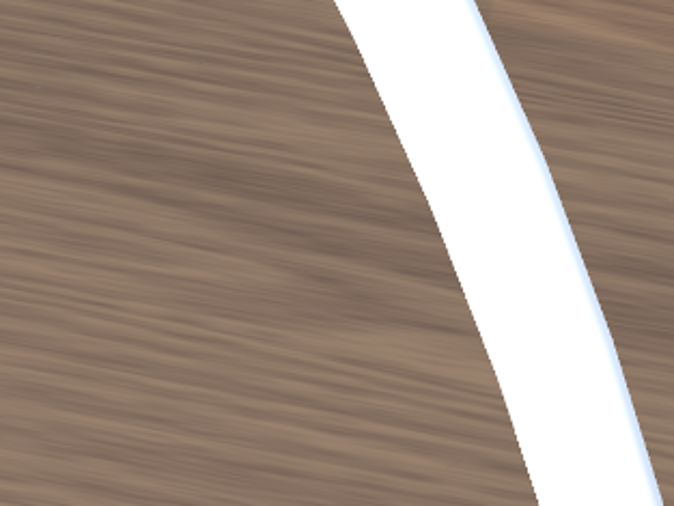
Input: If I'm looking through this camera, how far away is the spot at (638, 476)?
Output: Its depth is about 23.7 centimetres.
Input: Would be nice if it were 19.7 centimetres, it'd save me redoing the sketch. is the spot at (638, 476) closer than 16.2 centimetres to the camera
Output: nope
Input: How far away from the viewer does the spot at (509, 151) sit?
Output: The spot at (509, 151) sits about 22.6 centimetres away.
